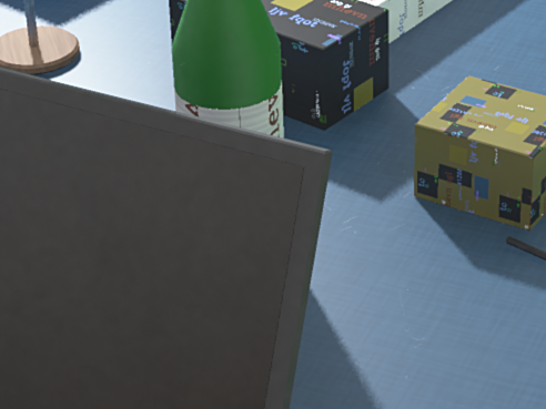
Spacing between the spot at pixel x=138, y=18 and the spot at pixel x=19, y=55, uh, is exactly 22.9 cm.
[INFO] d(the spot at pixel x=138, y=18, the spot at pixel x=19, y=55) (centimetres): 22.9
